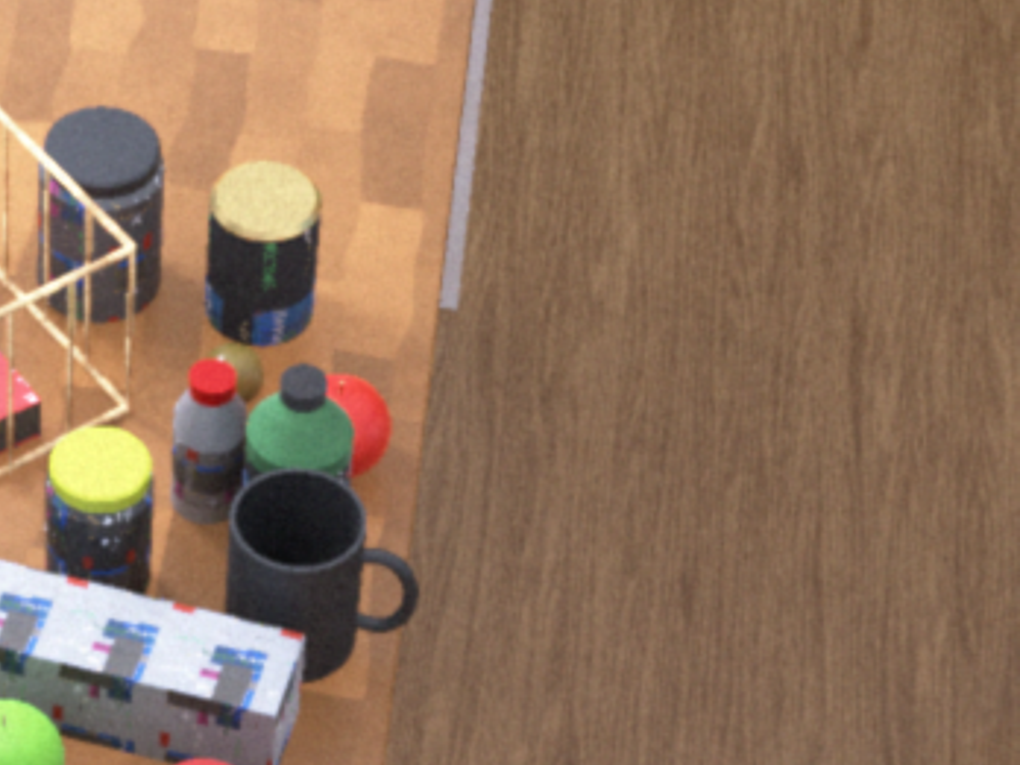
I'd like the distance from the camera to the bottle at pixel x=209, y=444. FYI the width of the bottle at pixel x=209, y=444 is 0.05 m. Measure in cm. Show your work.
True size: about 5.0 cm (as stated)
Edges: (172, 439), (246, 443)
Apparent size = sqrt((246 - 172)^2 + (443 - 439)^2) = 74 px
Focal length: about 4290 px
Distance = focal length * true size / apparent size = 4290 * 5.0 / 74 = 289.9 cm
